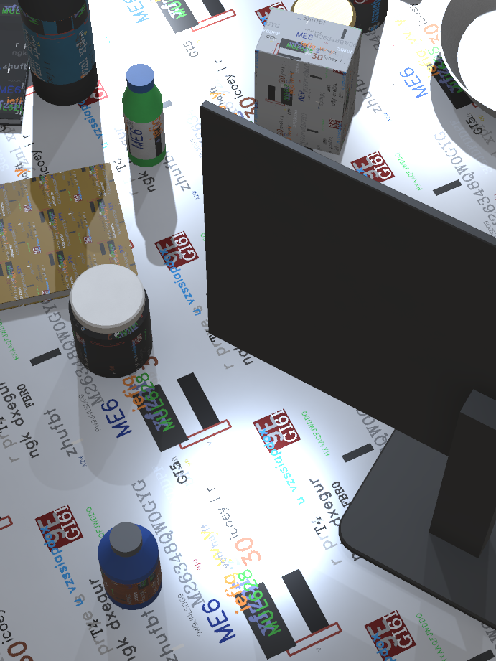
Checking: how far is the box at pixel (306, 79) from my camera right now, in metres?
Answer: Roughly 1.77 m.
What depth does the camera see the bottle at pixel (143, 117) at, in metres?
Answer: The bottle at pixel (143, 117) sits about 1.78 m away.
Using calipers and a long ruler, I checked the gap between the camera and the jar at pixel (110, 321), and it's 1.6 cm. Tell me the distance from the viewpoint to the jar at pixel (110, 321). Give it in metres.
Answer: I think there's been a mix-up: it looks like 1.64 m, not 1.6 cm.
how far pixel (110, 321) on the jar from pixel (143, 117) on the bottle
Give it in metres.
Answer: Close to 0.26 m.
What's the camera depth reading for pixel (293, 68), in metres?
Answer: 1.76 m, roughly.
